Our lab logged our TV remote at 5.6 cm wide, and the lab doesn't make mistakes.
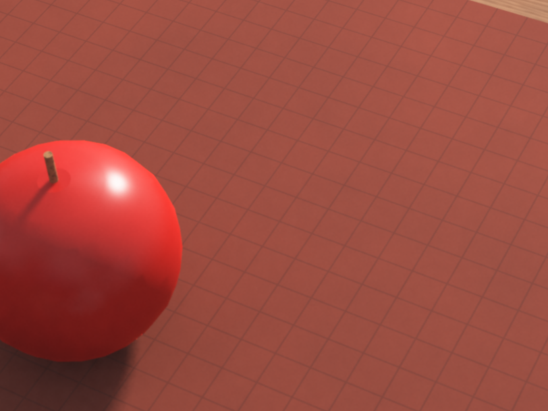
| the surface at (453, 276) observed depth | 43.4 cm. |
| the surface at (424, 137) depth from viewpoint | 47.5 cm. |
